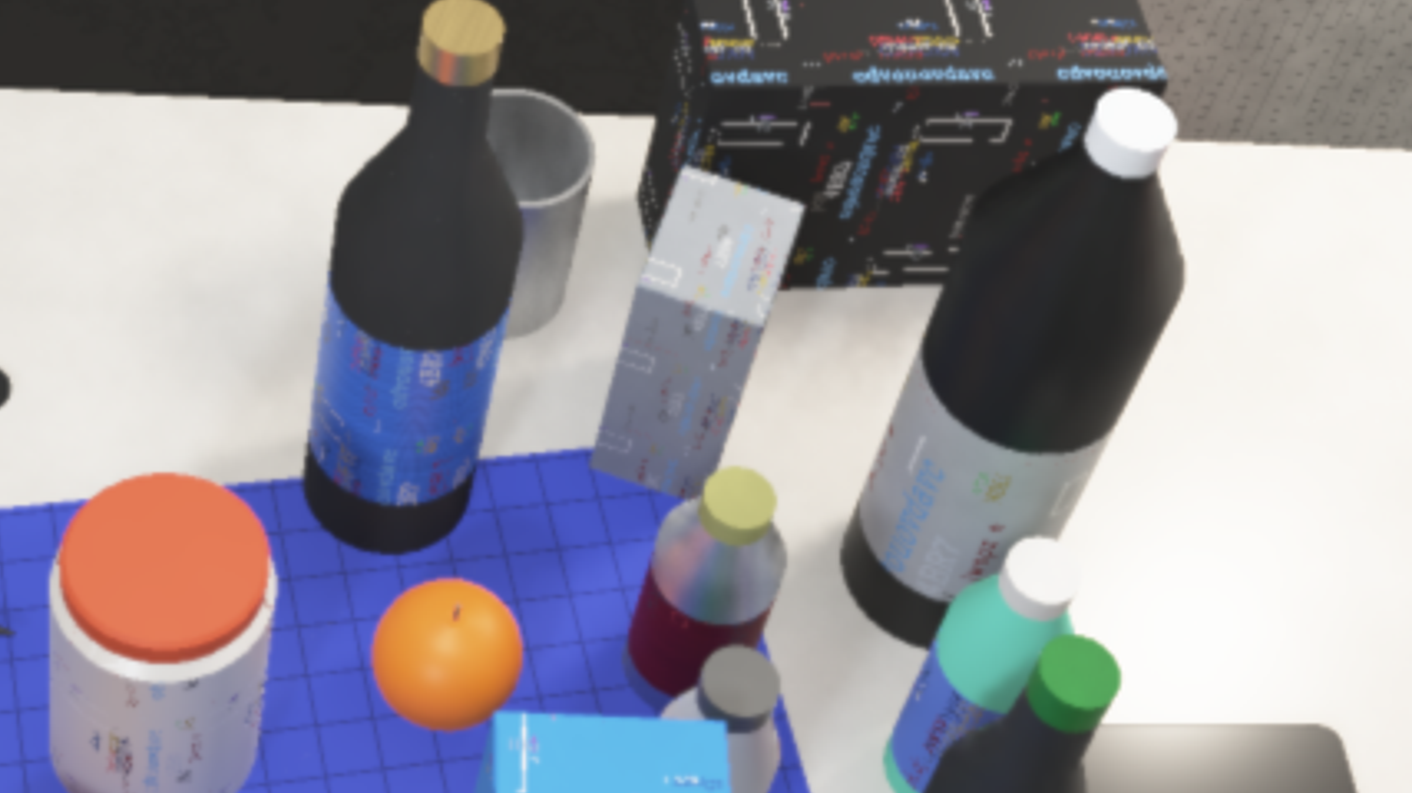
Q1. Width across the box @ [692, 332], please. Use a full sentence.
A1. Measured across, the box @ [692, 332] comes to 5.6 cm.

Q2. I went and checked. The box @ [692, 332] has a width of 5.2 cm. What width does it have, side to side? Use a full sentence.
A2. The width of the box @ [692, 332] is 5.2 cm.

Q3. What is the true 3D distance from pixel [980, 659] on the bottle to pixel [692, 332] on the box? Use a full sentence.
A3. The vector from pixel [980, 659] on the bottle to pixel [692, 332] on the box has a length of 17.3 cm.

